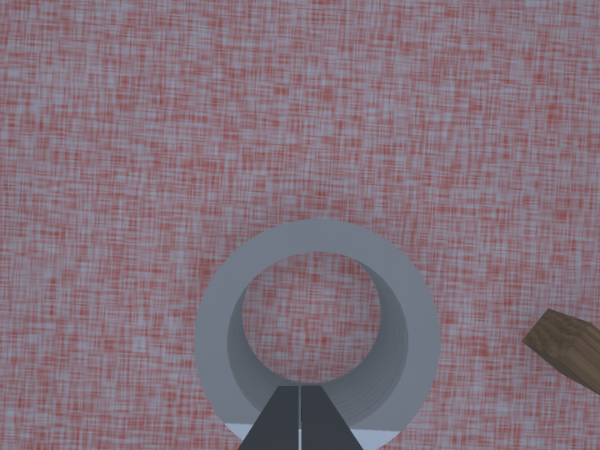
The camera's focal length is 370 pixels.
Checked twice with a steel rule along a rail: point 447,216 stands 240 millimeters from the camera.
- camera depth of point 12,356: 234 millimeters
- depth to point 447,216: 240 millimeters
